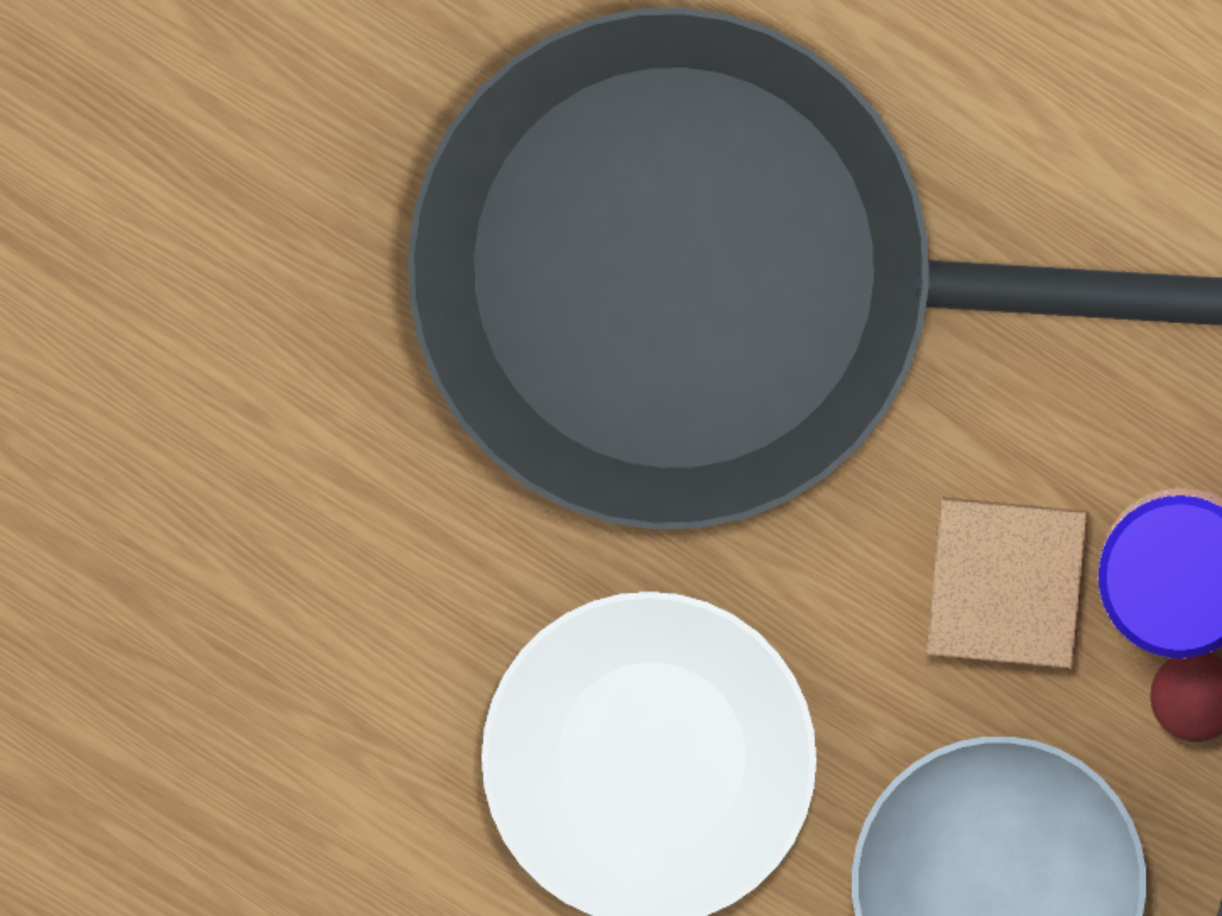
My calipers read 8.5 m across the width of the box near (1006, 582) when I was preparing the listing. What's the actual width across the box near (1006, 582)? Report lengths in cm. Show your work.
8.5 m can't be right, so I'll go by the picture.
Depth: about 393.6 cm
Edges: (935, 575), (1078, 589)
Size in the image = sqrt((1078 - 935)^2 + (589 - 575)^2) = 144 px
Focal length: about 8520 px
Physical size = depth * size in the image / focal length = 393.6 * 144 / 8520 = 6.7 cm
